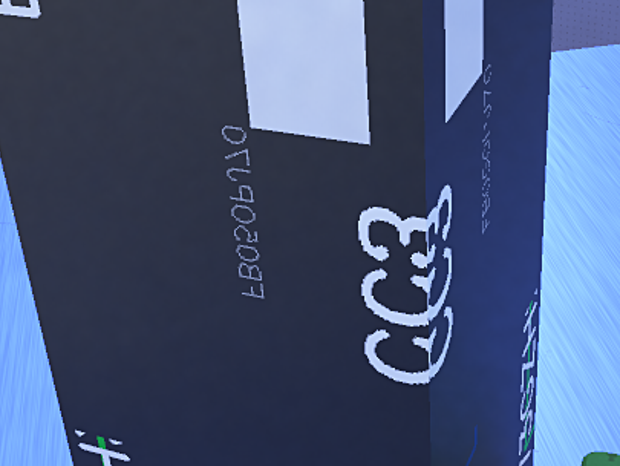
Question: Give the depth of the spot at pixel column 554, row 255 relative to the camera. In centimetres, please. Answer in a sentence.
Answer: Relative to the camera, the spot at pixel column 554, row 255 sits at a depth of 36.4 centimeters.

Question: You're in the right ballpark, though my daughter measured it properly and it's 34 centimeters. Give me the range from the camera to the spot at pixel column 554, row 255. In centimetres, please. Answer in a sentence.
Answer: Seen from the camera, the spot at pixel column 554, row 255 lies at a depth of 34 centimeters.

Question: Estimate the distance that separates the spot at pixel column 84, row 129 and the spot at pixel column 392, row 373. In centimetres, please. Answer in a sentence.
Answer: In the real scene, the spot at pixel column 84, row 129 and the spot at pixel column 392, row 373 are separated by 5.2 centimeters, point to point.

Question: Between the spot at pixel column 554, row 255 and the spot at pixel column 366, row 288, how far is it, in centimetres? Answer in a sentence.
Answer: The distance from the spot at pixel column 366, row 288 to the spot at pixel column 554, row 255 is 20.8 centimeters.

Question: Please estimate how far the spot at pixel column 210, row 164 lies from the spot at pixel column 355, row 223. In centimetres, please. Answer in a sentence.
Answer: The direct distance between the spot at pixel column 210, row 164 and the spot at pixel column 355, row 223 works out to 2 centimeters.

